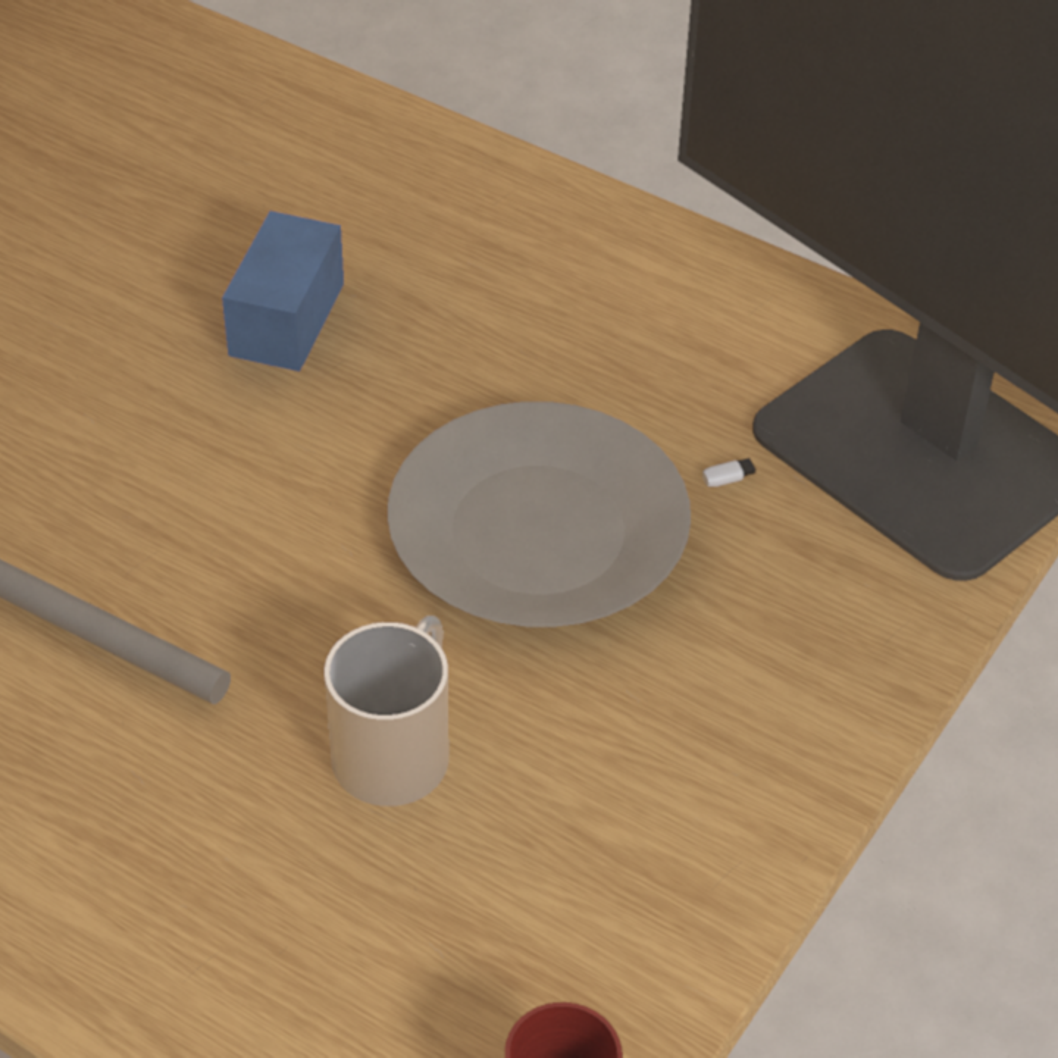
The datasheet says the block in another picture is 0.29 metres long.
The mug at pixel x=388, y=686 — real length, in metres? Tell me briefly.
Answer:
About 0.12 metres, I think.
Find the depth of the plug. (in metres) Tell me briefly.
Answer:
The camera is 1.77 metres from the plug.
